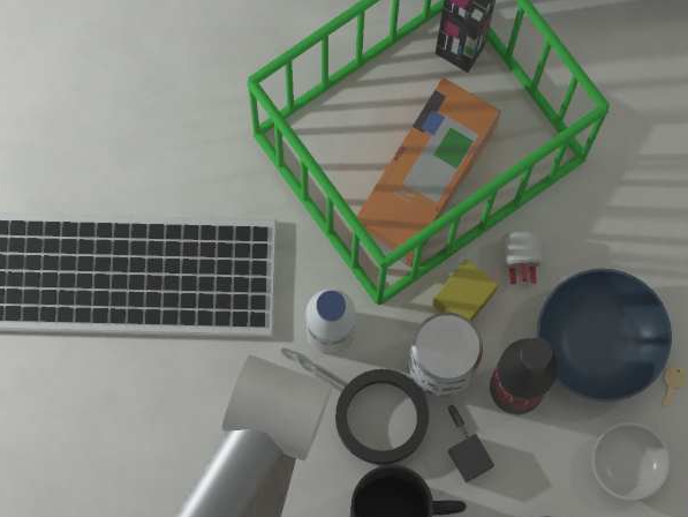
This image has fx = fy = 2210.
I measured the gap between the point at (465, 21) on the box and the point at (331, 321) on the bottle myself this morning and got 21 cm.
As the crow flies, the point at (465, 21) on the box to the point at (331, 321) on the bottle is 21 cm.
